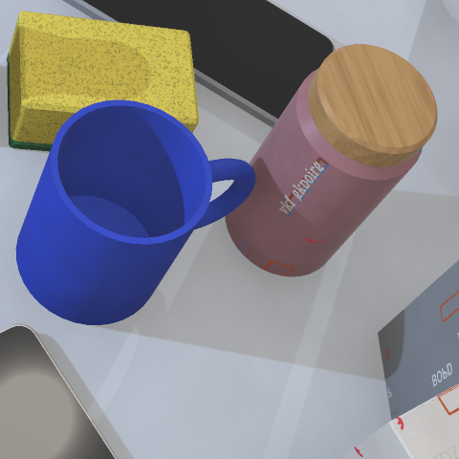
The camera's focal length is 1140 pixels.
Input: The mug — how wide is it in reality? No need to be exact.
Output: 3 inches
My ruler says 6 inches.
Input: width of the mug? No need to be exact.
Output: 6 inches
